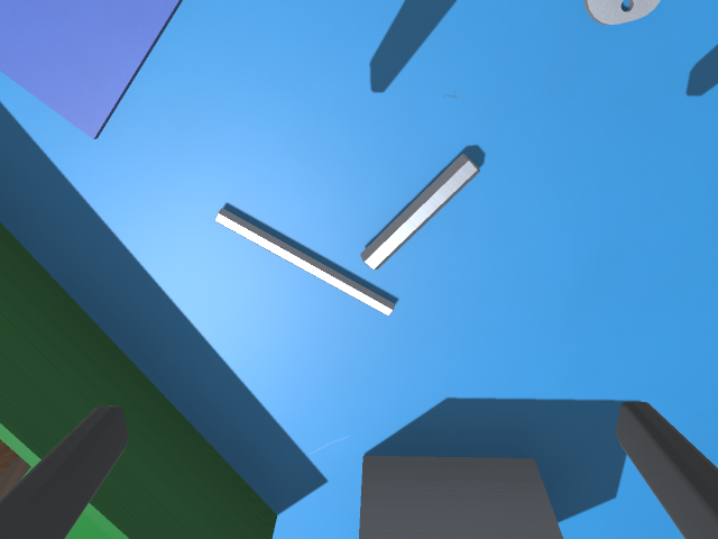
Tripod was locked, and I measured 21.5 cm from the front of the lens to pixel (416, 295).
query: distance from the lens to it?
21.5 cm
